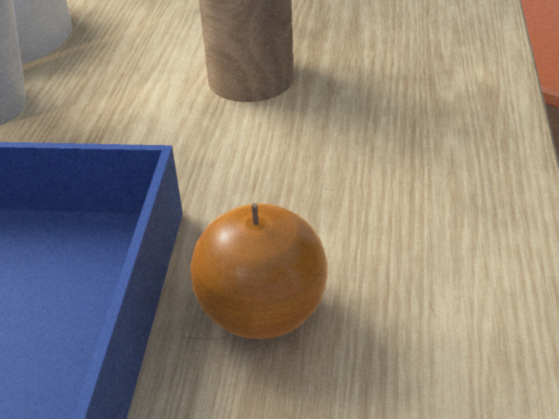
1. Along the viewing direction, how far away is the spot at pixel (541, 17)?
Roughly 1.497 m.
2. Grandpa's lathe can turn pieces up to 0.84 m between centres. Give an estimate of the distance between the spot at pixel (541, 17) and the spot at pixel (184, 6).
Roughly 1.074 m.
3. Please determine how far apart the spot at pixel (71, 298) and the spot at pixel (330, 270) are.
Roughly 0.126 m.
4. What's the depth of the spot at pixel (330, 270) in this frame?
Roughly 0.387 m.
